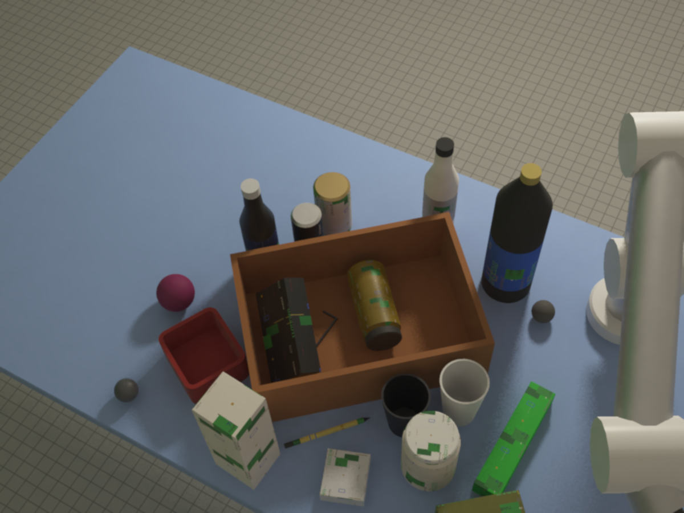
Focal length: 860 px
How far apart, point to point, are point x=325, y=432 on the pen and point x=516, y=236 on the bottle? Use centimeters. 43.4
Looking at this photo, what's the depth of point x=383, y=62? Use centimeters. 289.7
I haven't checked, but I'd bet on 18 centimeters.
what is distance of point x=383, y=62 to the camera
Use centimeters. 289.7
